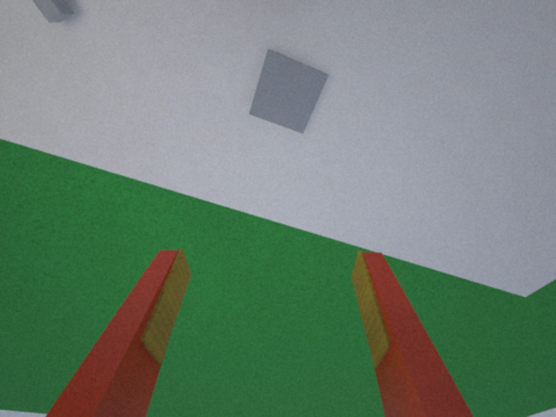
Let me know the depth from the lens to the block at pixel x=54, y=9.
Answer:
Approx. 24.4 centimeters
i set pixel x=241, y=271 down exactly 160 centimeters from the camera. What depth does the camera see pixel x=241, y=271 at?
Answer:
160 centimeters
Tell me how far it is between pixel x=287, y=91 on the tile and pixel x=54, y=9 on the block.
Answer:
Approx. 25.3 centimeters
